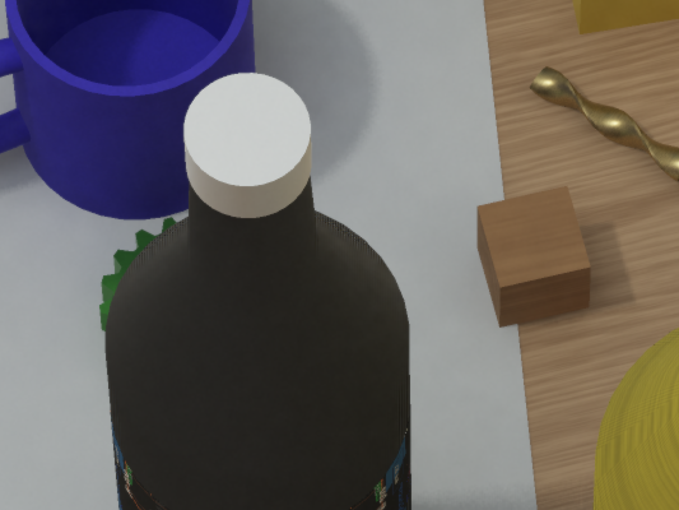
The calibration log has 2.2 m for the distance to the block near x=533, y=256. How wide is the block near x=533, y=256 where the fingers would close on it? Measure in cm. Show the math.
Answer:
Distance = 220.0 cm (from the question)
Edges: (483, 268), (583, 245)
Apparent size = sqrt((583 - 483)^2 + (268 - 245)^2) = 103 px
Focal length: about 7920 px
Actual size = distance * apparent size / focal length = 220.0 * 103 / 7920 = 2.9 cm
